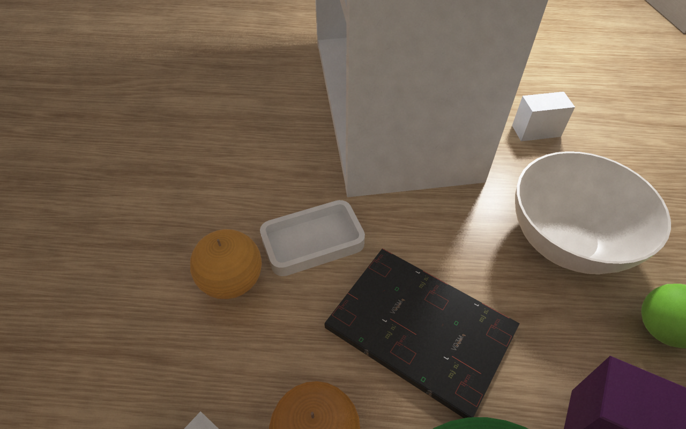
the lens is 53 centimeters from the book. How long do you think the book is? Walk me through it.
Distance ≈ 53.0 cm (given)
Edges: (348, 291), (495, 372)
Span in the image = sqrt((495 - 348)^2 + (372 - 291)^2) = 168 px
Focal length ≈ 480 px
Physical span = distance * span in the image / focal length = 53.0 * 168 / 480 = 18.6 cm
